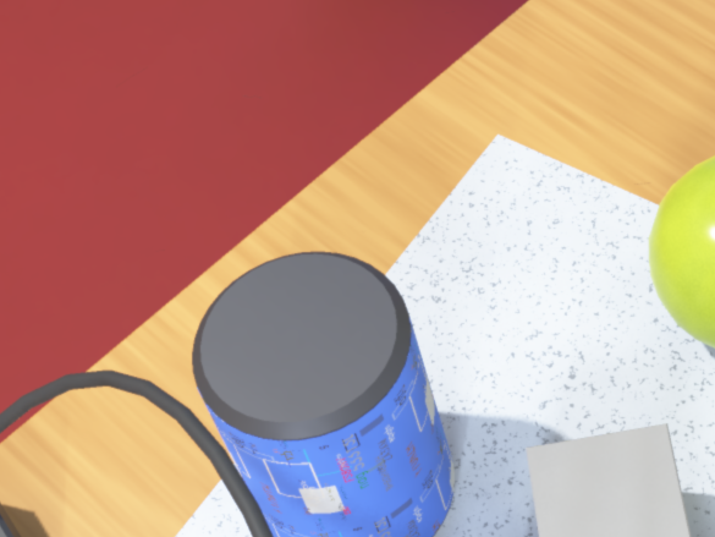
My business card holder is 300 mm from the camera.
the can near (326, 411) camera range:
574 mm.
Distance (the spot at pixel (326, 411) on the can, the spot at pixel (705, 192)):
171 mm.
